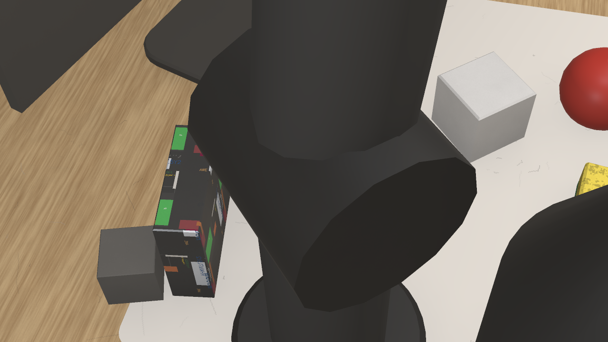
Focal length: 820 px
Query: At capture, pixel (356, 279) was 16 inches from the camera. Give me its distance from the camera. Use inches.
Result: 16
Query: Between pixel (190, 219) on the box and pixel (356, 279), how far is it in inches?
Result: 8
